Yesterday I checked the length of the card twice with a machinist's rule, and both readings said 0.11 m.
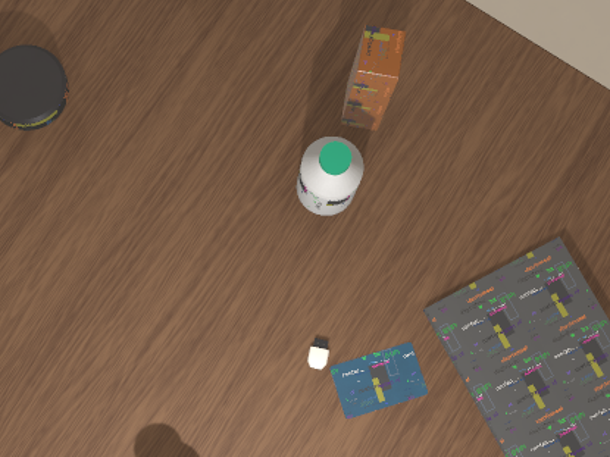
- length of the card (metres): 0.11
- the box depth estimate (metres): 1.79
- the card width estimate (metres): 0.07
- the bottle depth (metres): 1.85
